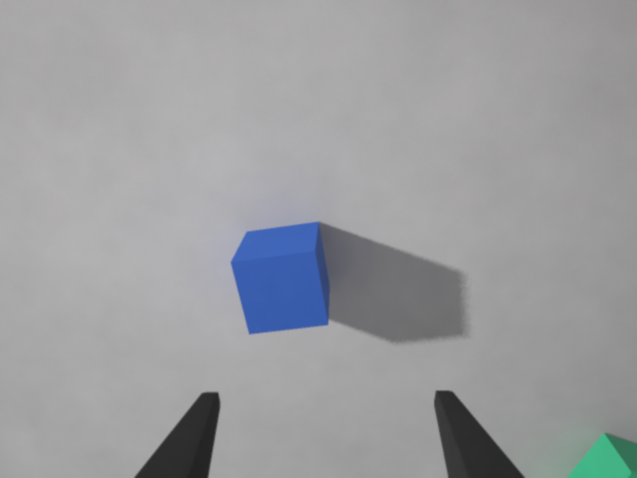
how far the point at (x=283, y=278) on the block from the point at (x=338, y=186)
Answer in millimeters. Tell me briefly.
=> Looks like 58 millimeters.
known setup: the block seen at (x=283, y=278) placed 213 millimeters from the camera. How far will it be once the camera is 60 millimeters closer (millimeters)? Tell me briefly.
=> That comes to 153 millimeters.
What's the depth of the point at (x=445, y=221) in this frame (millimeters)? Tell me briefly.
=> Depth: 241 millimeters.
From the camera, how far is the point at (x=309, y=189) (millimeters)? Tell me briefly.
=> Depth: 238 millimeters.
